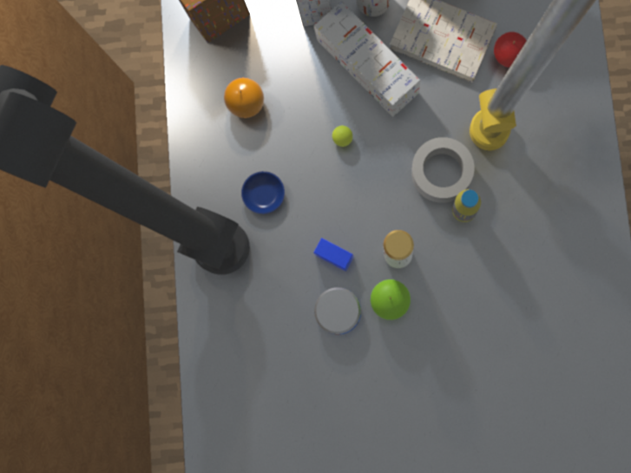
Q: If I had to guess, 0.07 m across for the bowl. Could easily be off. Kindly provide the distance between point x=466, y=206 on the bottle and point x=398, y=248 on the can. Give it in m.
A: It comes to 0.14 m.
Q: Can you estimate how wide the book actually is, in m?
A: About 0.18 m.
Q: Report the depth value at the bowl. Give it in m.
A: 1.6 m or so.
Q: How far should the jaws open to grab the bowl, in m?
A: Approximately 0.08 m.
